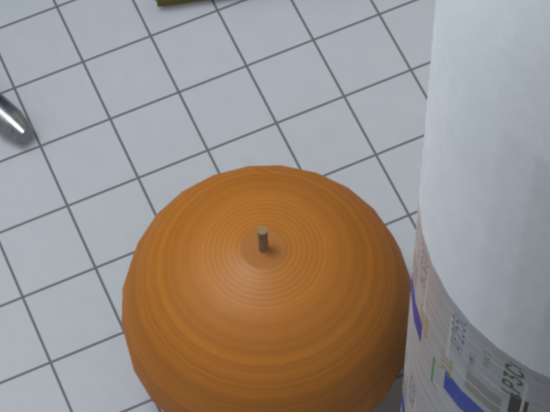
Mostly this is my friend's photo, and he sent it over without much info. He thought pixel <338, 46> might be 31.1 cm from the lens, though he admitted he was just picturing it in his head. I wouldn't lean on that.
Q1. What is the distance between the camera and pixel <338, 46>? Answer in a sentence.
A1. I'd say 59.9 cm.

